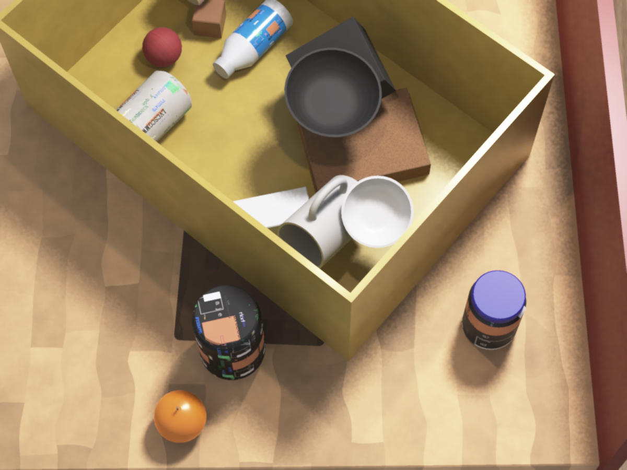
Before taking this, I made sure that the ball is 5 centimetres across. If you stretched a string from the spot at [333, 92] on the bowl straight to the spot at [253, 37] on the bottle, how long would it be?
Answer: ~16 centimetres
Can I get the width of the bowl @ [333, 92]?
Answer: ~11 centimetres
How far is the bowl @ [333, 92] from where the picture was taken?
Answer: ~163 centimetres
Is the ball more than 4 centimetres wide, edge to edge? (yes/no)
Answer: yes
